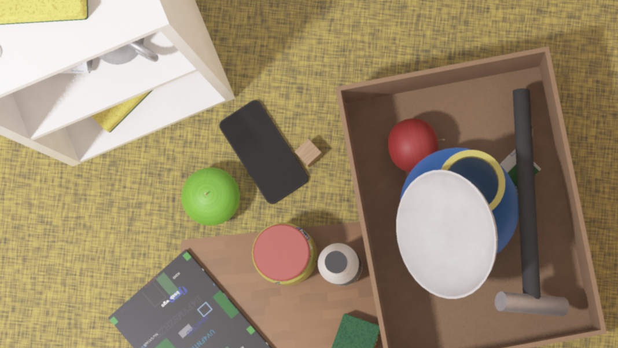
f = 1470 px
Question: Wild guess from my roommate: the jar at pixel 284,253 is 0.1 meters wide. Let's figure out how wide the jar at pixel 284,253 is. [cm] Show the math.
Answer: Depth ≈ 205.0 cm
Endpoints: (261, 231), (307, 277)
Span in the image = √((307 − 261)² + (277 − 231)²) = 65 px
Actual span = depth × span in the image / focal length = 205.0 × 65 / 1470 = 9.1 cm
